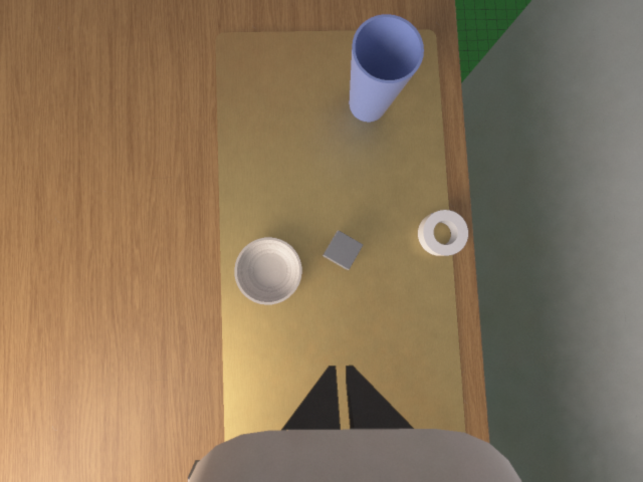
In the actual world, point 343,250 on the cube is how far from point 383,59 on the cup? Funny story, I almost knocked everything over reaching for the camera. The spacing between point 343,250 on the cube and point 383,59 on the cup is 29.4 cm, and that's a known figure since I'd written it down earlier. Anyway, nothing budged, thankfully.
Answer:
29.4 cm
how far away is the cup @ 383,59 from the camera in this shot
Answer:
It's 45.4 cm away.
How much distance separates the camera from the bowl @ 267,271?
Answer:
That's 48.7 cm.
